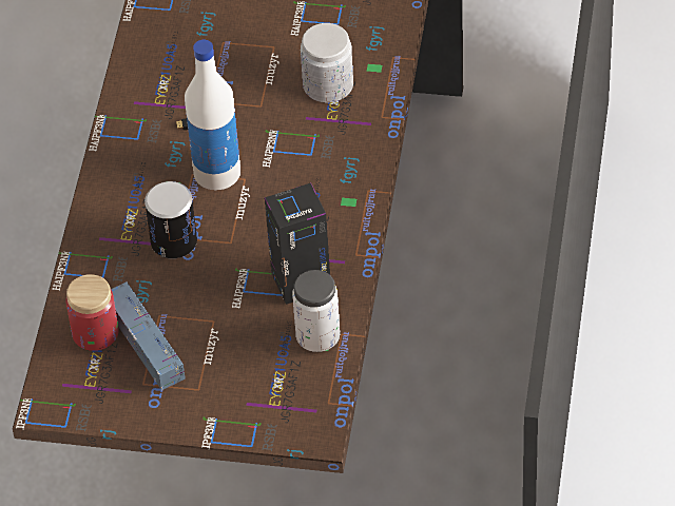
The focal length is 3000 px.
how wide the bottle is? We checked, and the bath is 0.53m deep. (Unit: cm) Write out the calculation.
Distance from the camera ≈ 468.2 cm
Edges: (186, 117), (234, 112)
Size in the image = √((234 - 186)² + (117 - 112)²) = 48 px
Real size = distance from the camera × size in the image / focal length = 468.2 × 48 / 3000 = 7.5 cm
